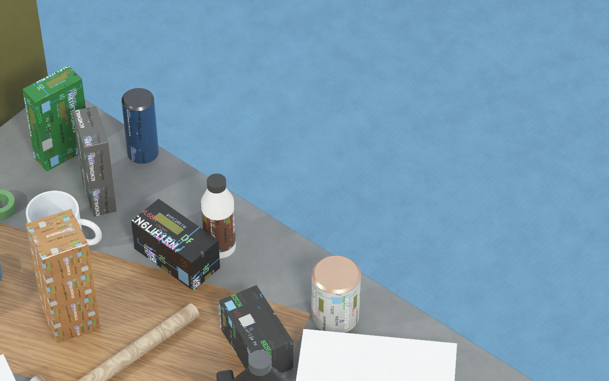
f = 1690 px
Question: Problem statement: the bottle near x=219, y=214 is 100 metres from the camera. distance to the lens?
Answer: I think there's been a mix-up: it looks like 2.62 metres, not 100 metres.

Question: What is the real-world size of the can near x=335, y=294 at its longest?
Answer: 0.12 metres

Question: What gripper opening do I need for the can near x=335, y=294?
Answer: 0.07 metres

